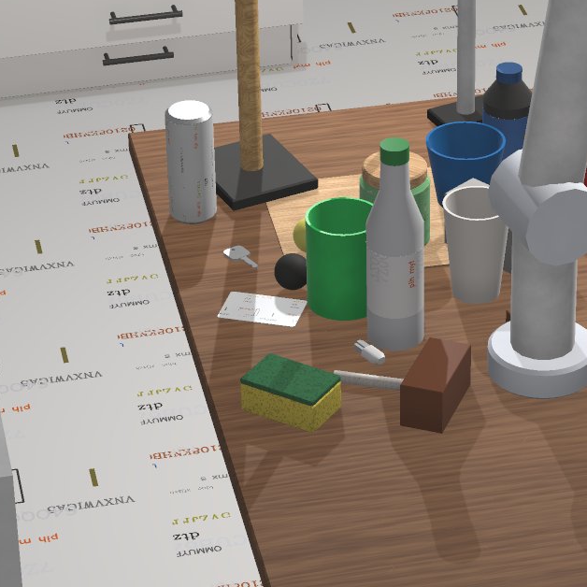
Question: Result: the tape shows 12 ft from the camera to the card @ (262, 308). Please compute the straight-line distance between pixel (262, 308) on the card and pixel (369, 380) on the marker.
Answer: 0.7 ft.

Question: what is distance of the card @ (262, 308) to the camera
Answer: 12 ft.

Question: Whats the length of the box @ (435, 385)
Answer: 0.4 ft.

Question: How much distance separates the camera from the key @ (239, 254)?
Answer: 12.4 ft.

